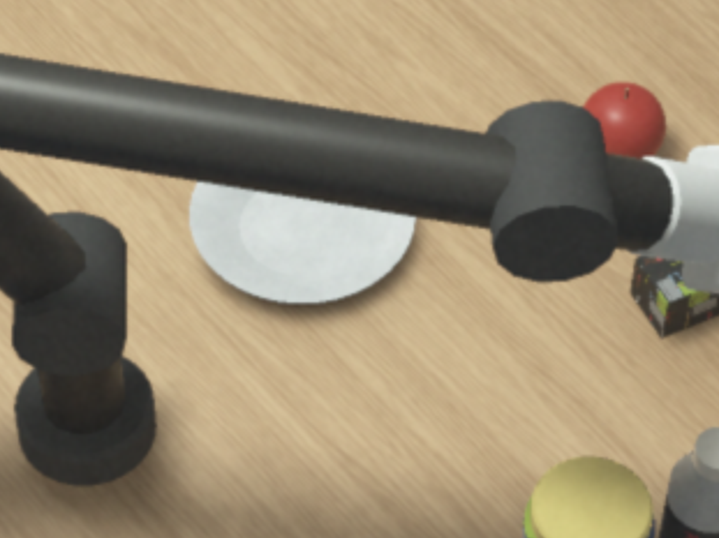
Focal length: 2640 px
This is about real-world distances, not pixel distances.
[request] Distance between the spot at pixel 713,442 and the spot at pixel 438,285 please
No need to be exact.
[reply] 0.3 metres
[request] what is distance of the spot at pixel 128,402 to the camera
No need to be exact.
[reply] 1.7 metres
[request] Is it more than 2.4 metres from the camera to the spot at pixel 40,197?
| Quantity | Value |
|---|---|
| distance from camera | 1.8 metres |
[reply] Nope
